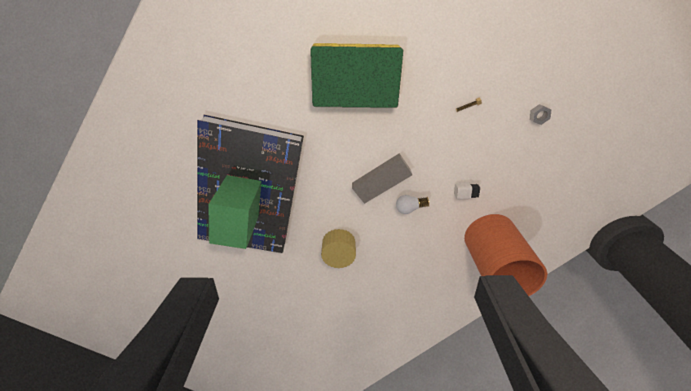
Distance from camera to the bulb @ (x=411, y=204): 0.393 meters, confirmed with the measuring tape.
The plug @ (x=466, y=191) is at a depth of 0.39 meters.
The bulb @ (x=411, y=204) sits 0.393 meters from the camera.
